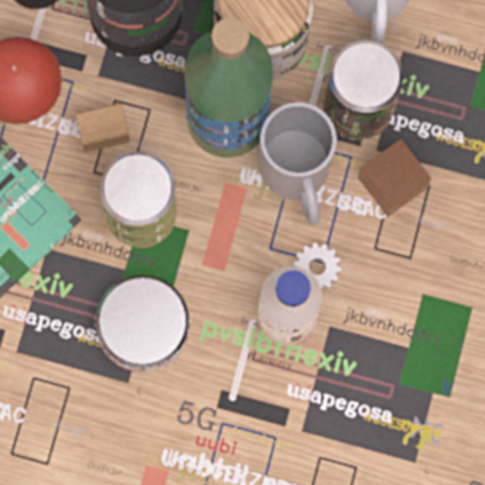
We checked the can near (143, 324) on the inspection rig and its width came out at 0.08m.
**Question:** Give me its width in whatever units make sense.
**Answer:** 0.08m wide.

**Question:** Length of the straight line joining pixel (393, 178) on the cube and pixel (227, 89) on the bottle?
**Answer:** 0.22m

